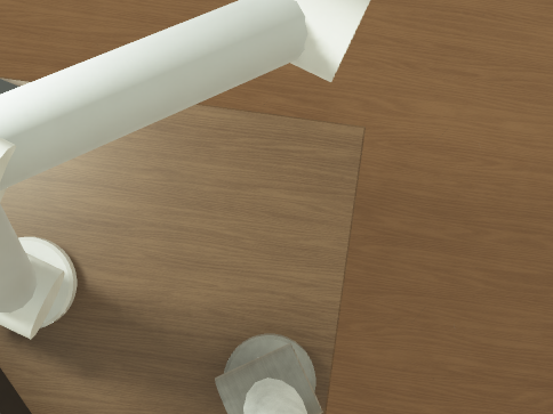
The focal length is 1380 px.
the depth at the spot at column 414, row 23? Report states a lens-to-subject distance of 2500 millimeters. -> 2500 millimeters
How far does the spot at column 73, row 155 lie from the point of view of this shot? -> 958 millimeters
